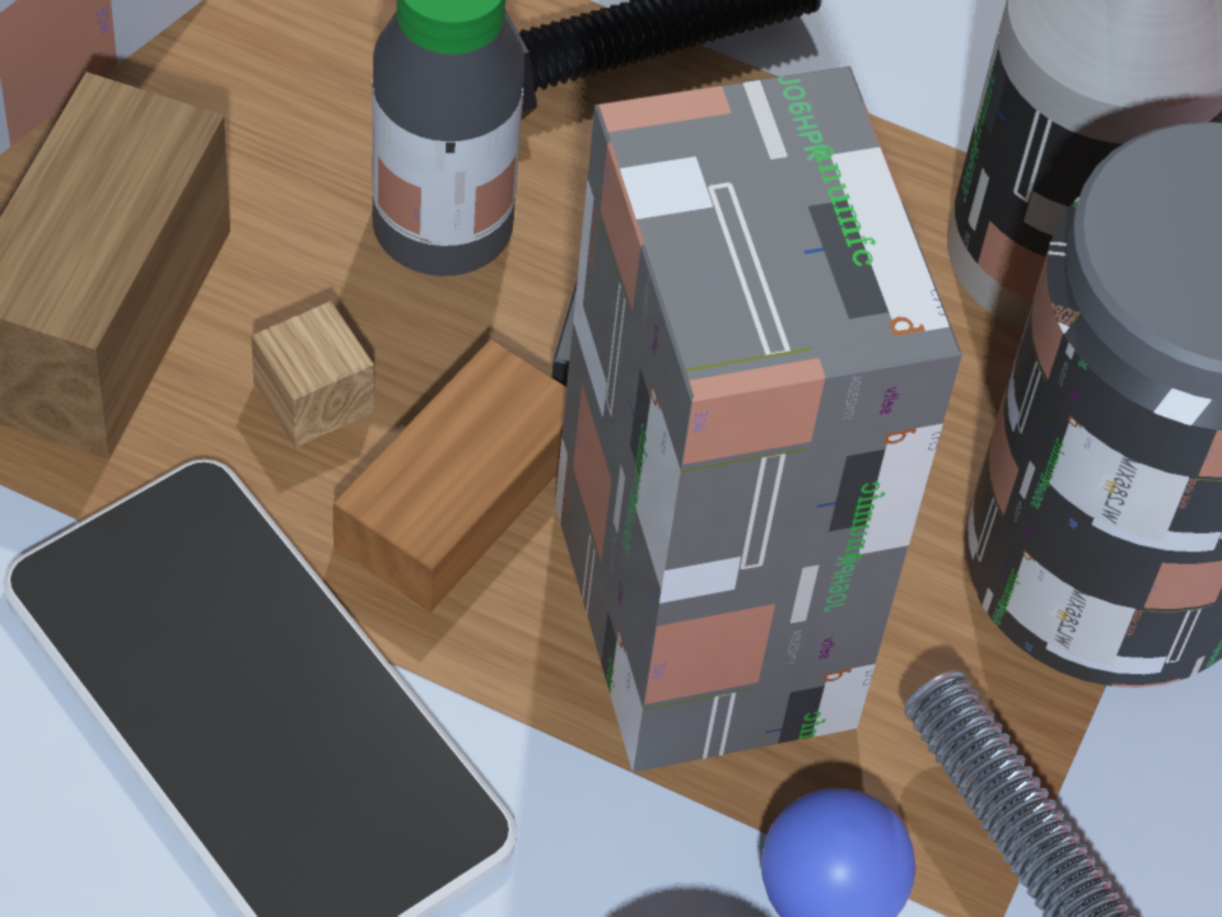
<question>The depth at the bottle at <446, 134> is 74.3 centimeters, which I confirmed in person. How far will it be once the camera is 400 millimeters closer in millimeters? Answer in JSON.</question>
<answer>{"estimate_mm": 343}</answer>
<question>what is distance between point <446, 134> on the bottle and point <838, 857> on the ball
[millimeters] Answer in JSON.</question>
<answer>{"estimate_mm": 203}</answer>
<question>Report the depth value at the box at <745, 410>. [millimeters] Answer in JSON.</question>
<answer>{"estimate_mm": 595}</answer>
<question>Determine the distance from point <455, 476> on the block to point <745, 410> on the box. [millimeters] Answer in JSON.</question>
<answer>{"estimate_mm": 152}</answer>
